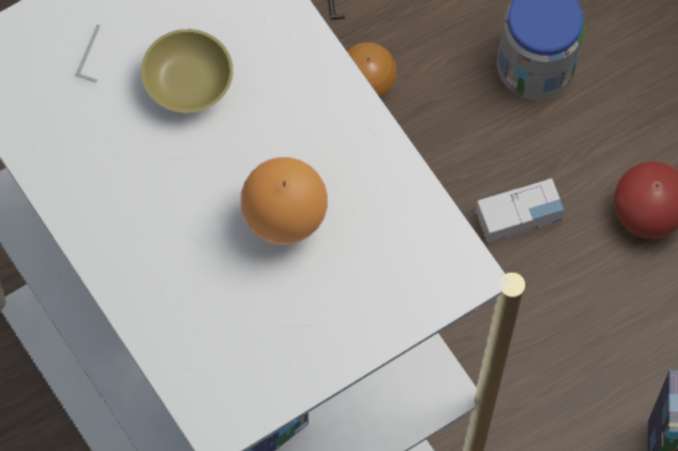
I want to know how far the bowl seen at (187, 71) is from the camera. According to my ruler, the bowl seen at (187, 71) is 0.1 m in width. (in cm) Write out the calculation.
Real size = 10.0 cm (as stated)
Opposite edges: (141, 70), (233, 70)
Size in the image = 233 - 141 = 92 px
Focal length ≈ 2850 px
Depth = focal length * real size / size in the image = 2850 * 10.0 / 92 = 309.8 cm
